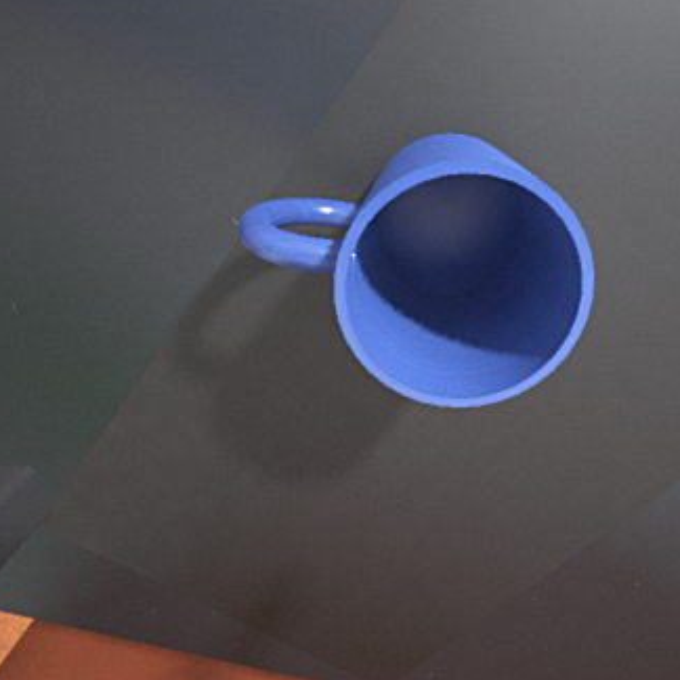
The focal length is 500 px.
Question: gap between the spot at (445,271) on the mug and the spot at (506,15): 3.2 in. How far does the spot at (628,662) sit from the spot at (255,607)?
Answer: roughly 8.9 in

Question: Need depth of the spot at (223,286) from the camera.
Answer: roughly 8.1 in

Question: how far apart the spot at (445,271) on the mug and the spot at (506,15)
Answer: 3.2 in

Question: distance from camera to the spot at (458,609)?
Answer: roughly 10.6 in

